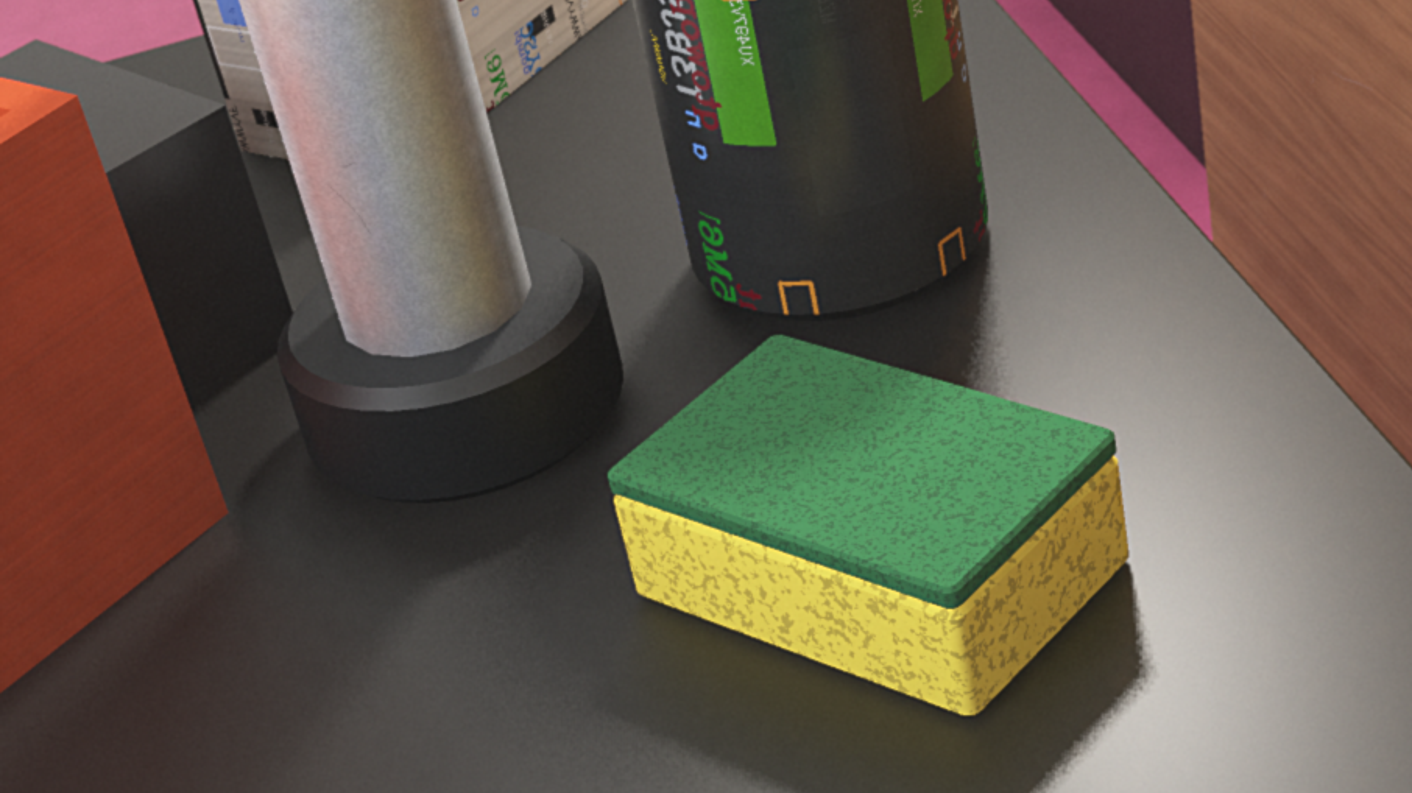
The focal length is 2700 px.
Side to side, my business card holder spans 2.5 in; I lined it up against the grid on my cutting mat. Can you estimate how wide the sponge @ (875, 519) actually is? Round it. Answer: 3 in
